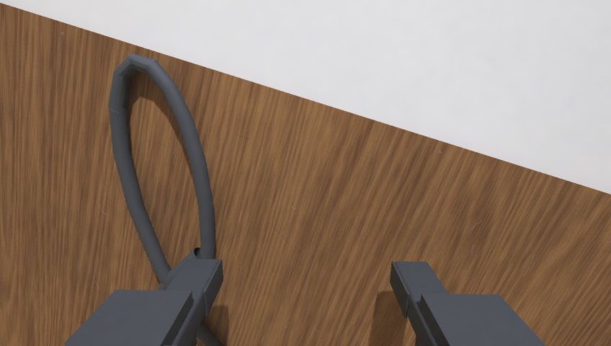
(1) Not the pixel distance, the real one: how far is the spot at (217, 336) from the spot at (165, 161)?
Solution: My estimate is 9.2 cm.
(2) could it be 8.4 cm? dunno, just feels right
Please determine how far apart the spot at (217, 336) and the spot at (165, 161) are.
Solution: Around 9.2 cm, point to point.
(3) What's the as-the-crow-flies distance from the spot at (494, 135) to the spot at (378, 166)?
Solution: They're about 4.5 cm apart.
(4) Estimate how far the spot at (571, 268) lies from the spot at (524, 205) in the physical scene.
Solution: approx 3.5 cm
